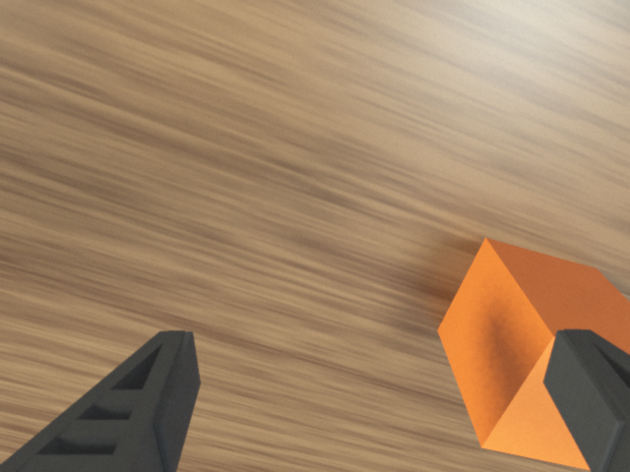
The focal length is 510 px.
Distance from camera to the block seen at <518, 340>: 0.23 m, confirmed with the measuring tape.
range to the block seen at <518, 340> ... 0.23 m.
